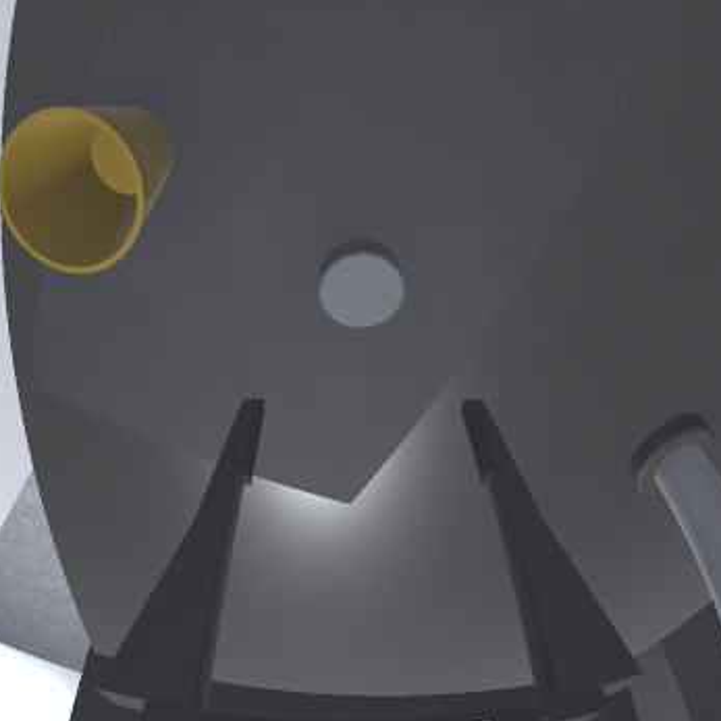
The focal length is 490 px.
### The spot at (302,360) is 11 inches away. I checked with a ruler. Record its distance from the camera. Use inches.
11 inches

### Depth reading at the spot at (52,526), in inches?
15.3 inches

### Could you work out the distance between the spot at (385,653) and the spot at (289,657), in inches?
4.8 inches

